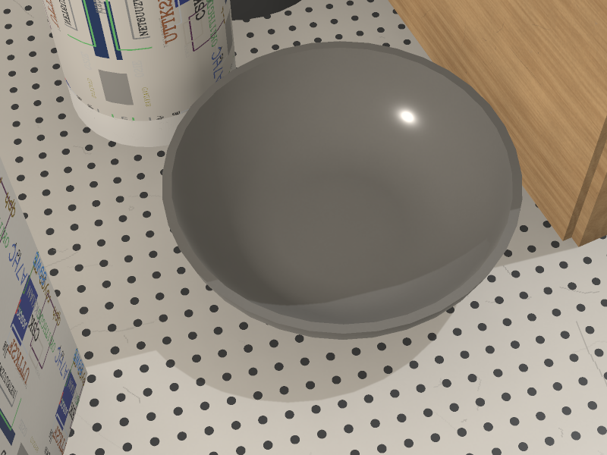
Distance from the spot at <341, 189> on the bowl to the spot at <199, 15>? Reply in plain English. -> About 7.7 cm.
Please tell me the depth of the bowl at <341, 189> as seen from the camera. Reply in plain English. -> Around 37.5 cm.
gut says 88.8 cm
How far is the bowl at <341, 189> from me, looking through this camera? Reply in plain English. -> Roughly 37.5 cm from the viewpoint.
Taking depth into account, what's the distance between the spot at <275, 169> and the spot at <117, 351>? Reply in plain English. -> approx 8.4 cm
